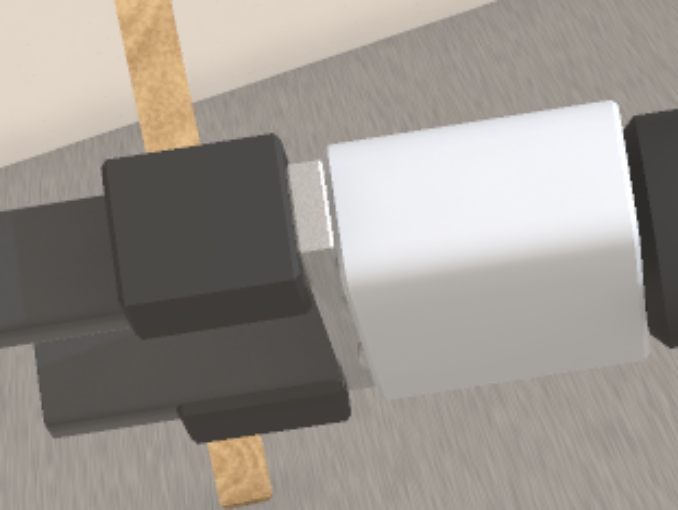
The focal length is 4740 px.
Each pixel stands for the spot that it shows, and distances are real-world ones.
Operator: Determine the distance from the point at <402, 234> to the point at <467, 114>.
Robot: Around 3.114 m
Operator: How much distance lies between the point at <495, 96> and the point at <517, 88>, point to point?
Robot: Around 0.025 m
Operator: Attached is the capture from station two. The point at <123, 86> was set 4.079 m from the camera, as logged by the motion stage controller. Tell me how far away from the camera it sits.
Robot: 4.079 m
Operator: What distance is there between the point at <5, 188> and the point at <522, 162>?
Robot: Around 3.189 m
